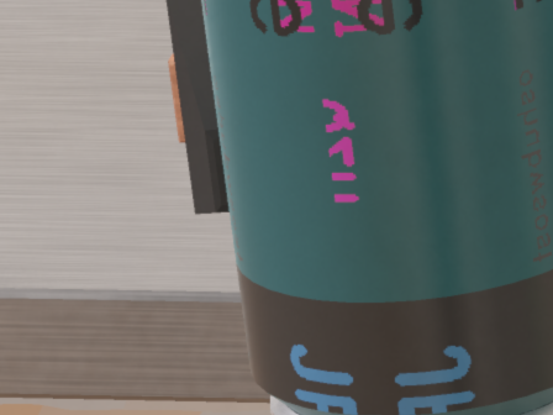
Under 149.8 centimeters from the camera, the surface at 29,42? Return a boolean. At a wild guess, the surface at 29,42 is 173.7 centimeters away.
True

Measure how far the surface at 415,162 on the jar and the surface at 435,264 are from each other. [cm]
1.8 centimeters

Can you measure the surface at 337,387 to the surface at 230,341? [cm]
35.2 centimeters

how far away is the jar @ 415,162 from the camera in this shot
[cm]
69.9 centimeters

